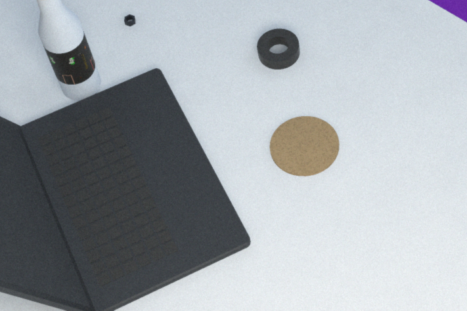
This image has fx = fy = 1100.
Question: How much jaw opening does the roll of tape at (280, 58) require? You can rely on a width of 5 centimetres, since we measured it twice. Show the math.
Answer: Real size = 5.0 cm, as given
So the width is 5.0 cm.
